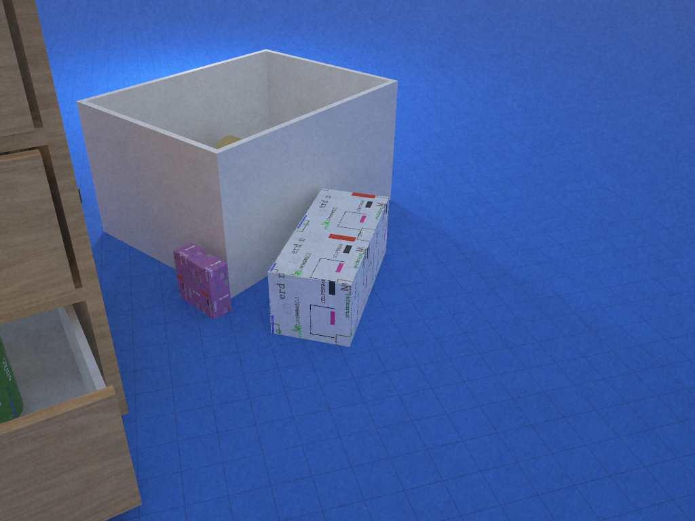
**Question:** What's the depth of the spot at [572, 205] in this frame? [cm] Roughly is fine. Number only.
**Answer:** 117

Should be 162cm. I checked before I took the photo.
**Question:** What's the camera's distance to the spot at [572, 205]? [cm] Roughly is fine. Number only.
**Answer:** 162

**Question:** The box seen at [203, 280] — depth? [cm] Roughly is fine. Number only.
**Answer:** 116

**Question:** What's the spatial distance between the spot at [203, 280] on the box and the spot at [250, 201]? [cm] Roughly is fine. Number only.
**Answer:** 17

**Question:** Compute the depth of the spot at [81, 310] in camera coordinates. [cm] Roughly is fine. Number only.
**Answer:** 98

